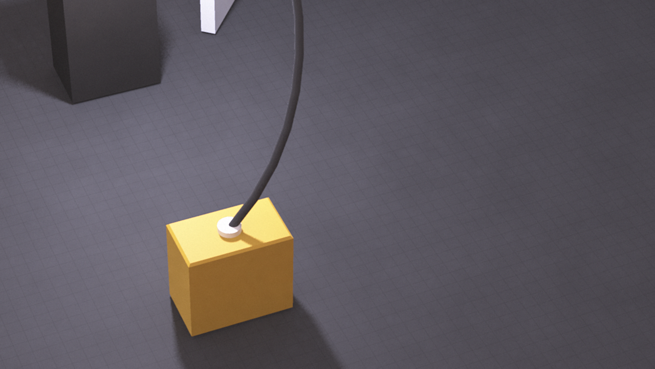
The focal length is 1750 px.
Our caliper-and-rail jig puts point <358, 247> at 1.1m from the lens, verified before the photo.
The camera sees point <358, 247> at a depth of 1.1m.
